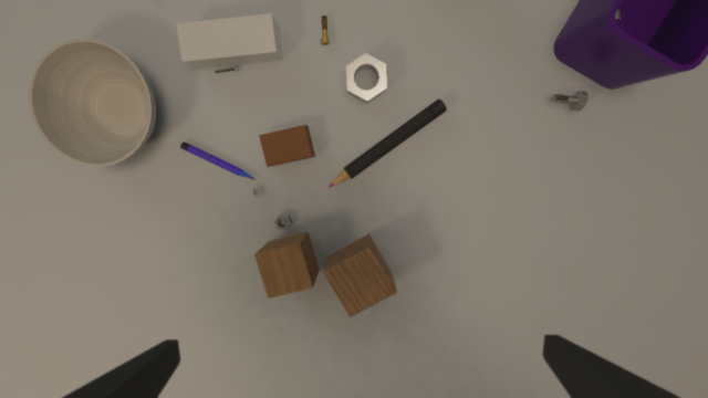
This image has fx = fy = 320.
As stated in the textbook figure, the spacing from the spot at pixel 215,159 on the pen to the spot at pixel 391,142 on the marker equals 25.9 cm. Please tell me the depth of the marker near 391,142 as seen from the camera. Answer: The depth is 44.7 cm.
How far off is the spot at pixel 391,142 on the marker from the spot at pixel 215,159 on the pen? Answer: It comes to 25.9 cm.
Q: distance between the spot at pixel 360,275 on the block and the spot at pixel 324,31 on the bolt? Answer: I get 33.8 cm.
